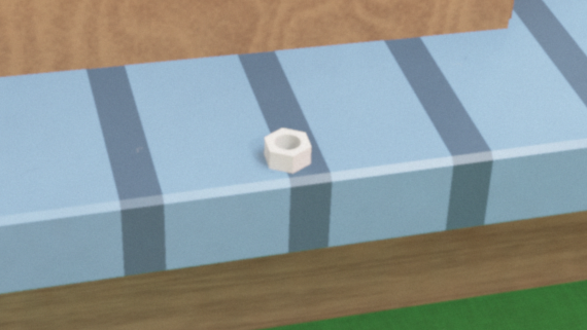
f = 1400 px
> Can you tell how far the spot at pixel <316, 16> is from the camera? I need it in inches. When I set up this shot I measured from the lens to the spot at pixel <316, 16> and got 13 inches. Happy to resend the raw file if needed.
13
